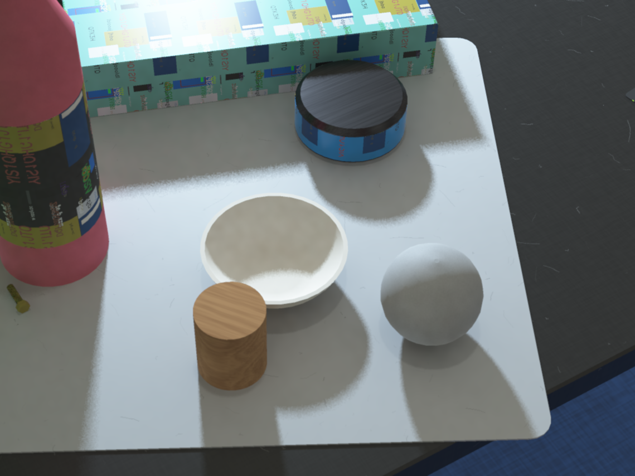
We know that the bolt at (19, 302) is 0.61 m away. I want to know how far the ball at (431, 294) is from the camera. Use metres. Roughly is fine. Roughly 0.57 m.
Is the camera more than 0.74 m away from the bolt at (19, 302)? No.
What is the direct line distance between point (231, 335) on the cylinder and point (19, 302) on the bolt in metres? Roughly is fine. Roughly 0.12 m.
